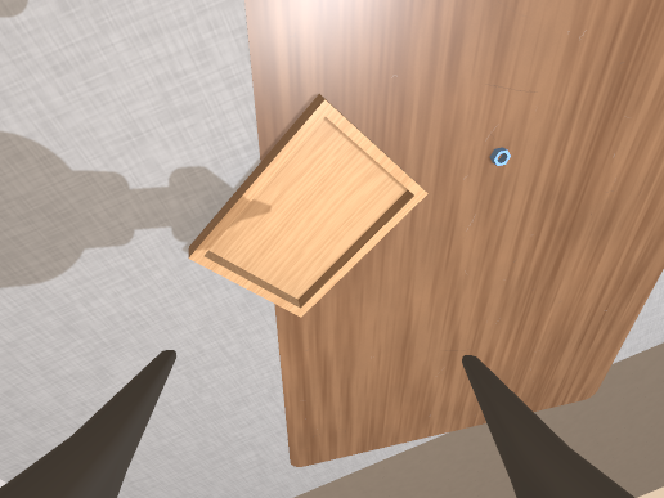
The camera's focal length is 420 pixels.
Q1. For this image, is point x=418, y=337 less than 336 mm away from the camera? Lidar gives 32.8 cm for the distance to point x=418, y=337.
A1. Yep

